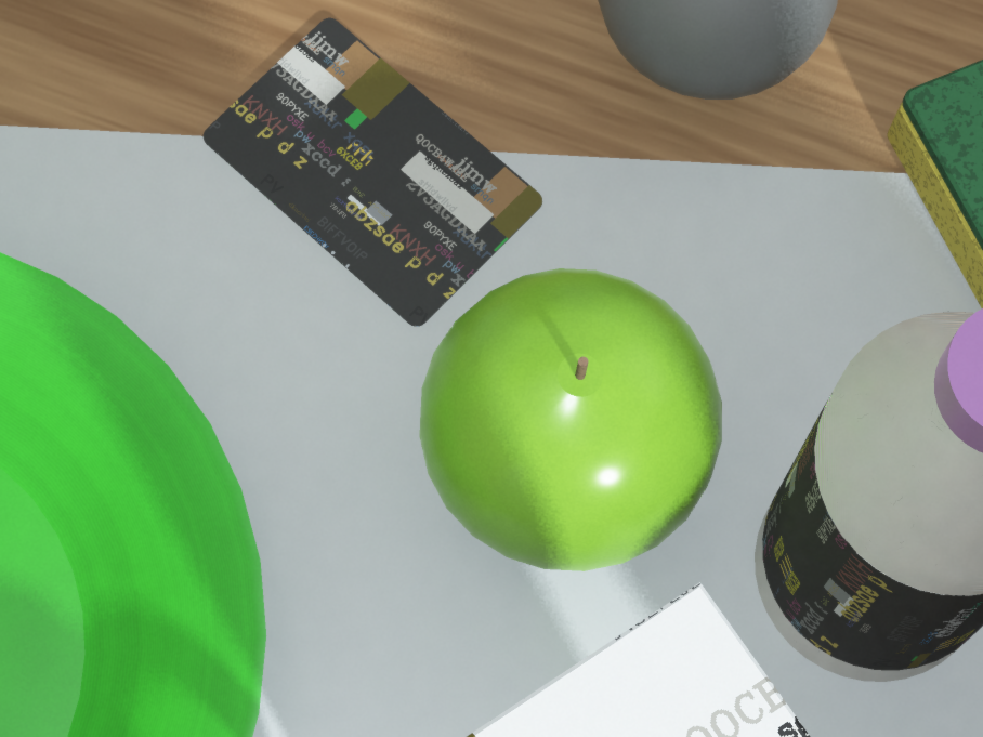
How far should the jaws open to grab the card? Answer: 5.4 cm
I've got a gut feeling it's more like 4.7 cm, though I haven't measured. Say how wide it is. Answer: 5.4 cm
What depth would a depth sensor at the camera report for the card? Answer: 67 cm
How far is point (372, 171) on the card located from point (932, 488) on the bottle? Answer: 22.2 cm
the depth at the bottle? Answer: 50.2 cm
